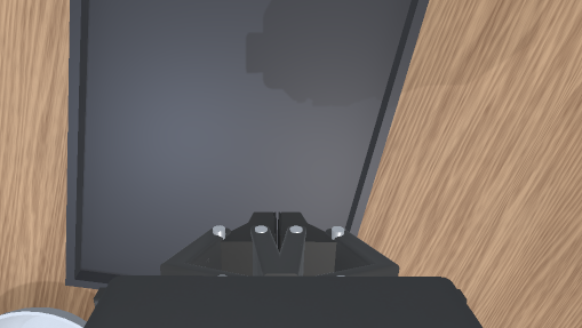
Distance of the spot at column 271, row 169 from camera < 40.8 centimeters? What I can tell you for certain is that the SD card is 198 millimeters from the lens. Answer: Yes
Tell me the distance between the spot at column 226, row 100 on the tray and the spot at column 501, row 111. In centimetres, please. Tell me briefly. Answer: I get 18.6 centimeters.
